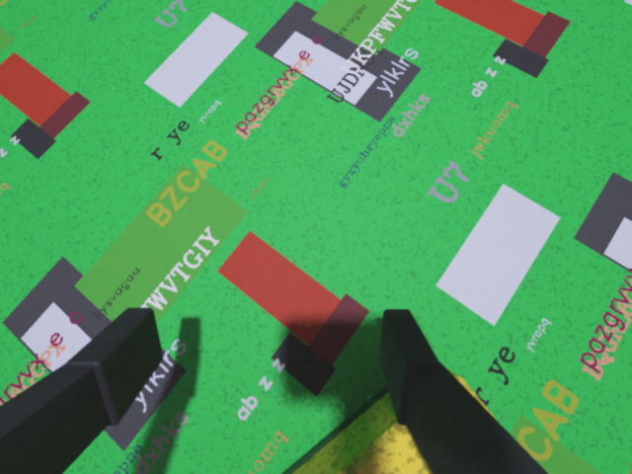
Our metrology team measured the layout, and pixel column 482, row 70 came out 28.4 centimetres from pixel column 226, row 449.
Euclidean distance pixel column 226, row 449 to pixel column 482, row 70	28.4 centimetres
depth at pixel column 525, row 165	17.2 centimetres
